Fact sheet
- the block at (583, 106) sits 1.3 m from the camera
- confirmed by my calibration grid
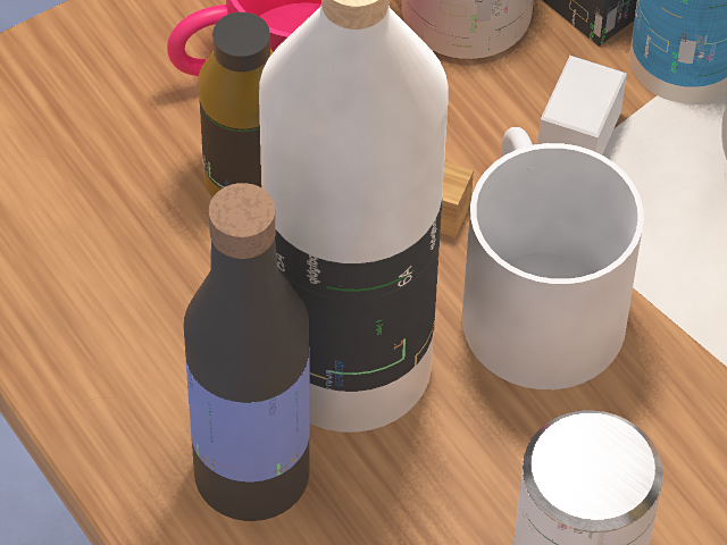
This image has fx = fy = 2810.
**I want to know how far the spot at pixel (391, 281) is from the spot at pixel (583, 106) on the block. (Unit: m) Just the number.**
0.2

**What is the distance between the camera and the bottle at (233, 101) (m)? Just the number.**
1.24

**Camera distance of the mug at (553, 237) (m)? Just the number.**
1.28

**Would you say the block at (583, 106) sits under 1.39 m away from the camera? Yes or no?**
yes

